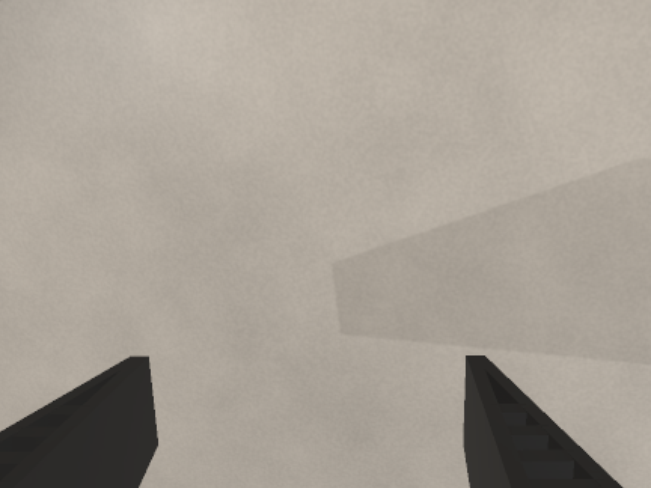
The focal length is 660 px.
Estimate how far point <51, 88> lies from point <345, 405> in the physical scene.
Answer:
roughly 87 mm
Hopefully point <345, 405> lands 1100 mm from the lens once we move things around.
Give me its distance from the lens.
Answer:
roughly 143 mm
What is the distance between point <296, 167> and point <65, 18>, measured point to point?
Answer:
roughly 50 mm
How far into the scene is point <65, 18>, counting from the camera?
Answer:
roughly 125 mm
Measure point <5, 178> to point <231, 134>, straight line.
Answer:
roughly 52 mm
